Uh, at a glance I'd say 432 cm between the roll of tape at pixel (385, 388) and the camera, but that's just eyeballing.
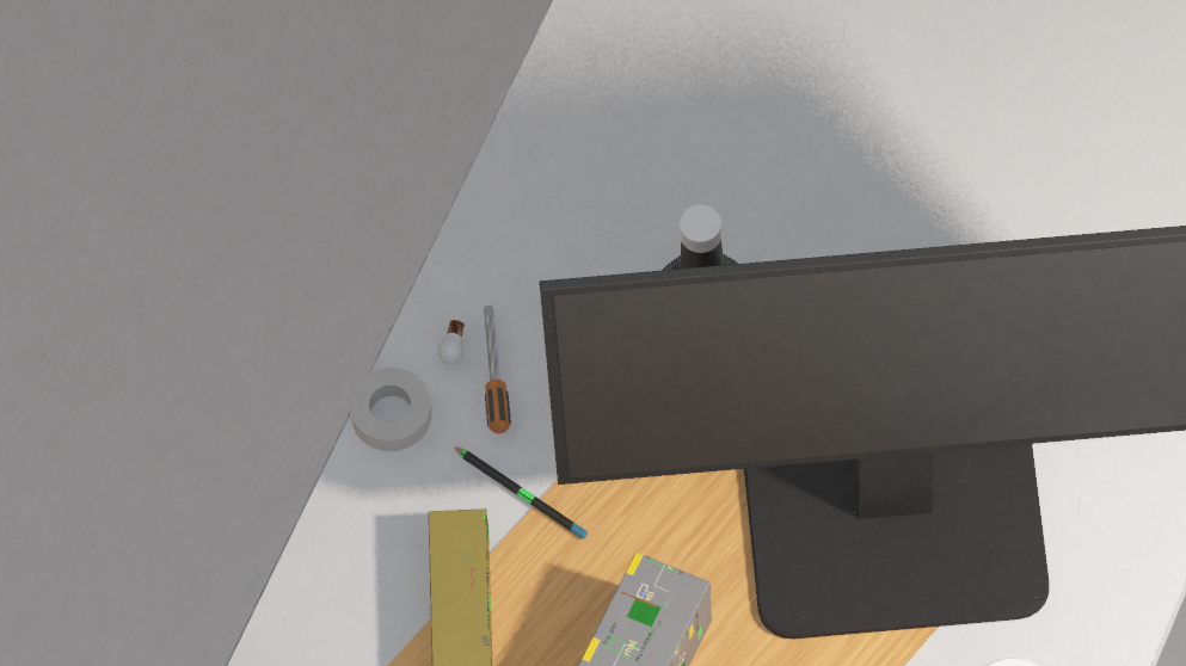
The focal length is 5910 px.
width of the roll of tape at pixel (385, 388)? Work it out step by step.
Distance from the camera ≈ 450.0 cm
Opposite edges: (350, 409), (430, 409)
Span in pixels = 430 - 350 = 80 px
Real span = distance from the camera · span in pixels / focal length = 450.0 · 80 / 5910 = 6.1 cm
